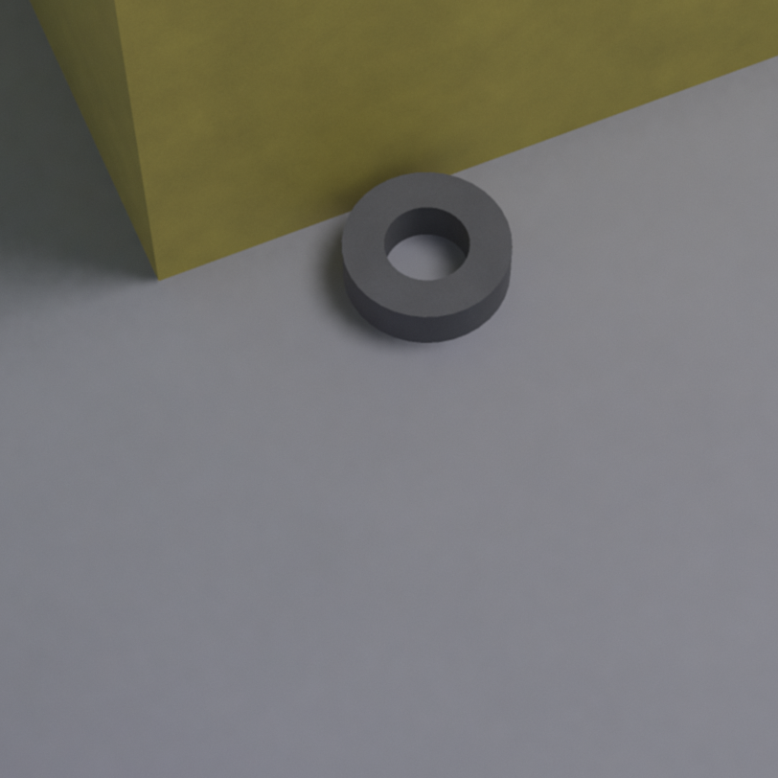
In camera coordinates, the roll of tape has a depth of 98 cm.
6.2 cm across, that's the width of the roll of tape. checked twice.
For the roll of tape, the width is 6.2 cm.
